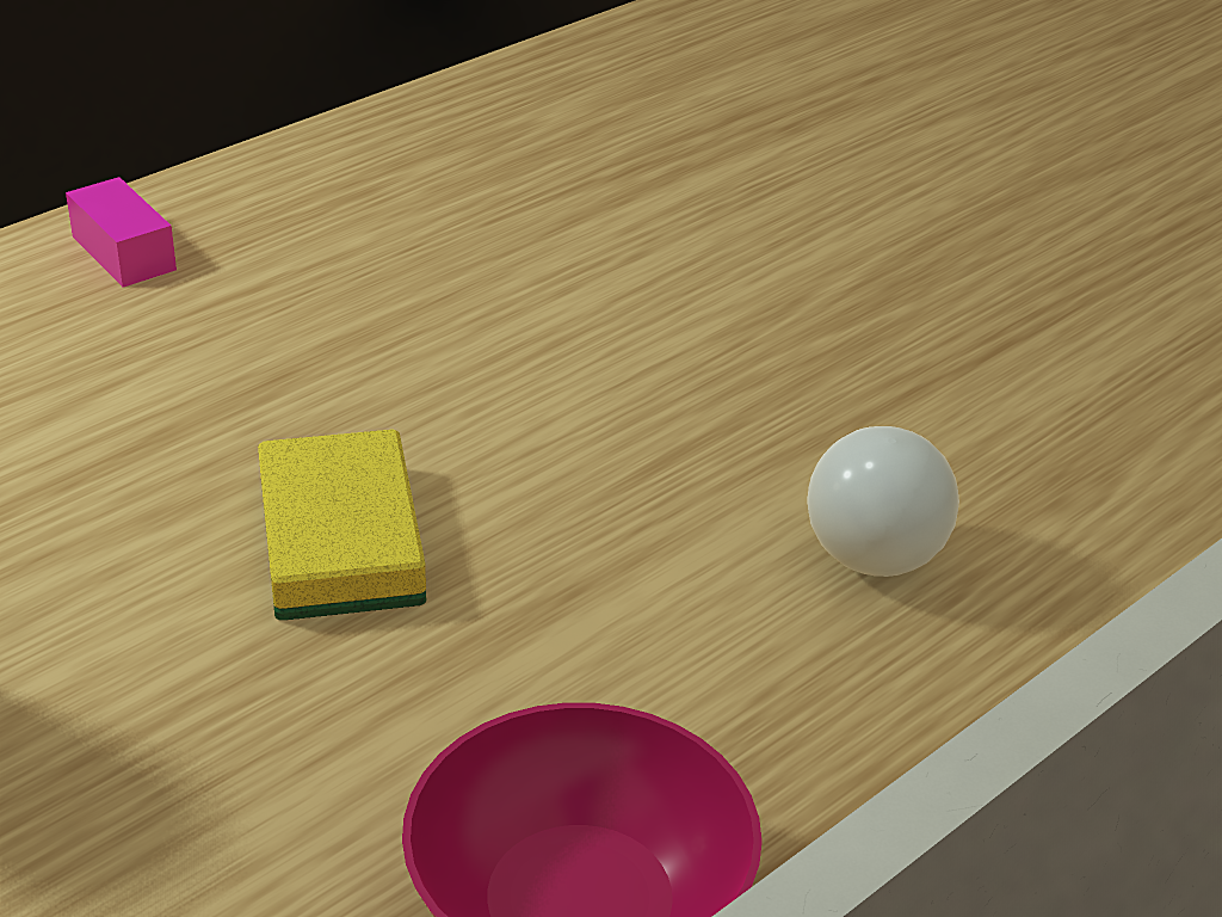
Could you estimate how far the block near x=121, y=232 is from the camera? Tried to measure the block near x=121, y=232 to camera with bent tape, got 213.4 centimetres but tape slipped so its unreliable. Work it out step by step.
Physical size ≈ 4.1 cm
Edge pixels: (93, 257), (148, 204)
Apparent size = √((148 − 93)² + (257 − 204)²) = 76 px
Focal length ≈ 1950 px
Distance from the camera = focal length × physical size / apparent size = 1950 × 4.1 / 76 = 105.2 cm
